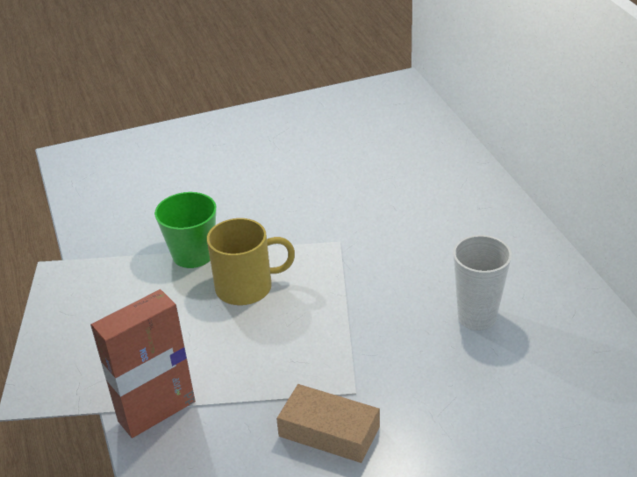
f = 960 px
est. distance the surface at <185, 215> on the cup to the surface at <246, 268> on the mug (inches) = 7
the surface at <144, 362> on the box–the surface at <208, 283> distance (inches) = 11
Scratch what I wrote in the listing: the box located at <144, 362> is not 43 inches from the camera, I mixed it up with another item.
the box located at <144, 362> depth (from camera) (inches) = 44
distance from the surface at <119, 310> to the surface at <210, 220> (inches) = 12
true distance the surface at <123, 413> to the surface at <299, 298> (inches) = 12
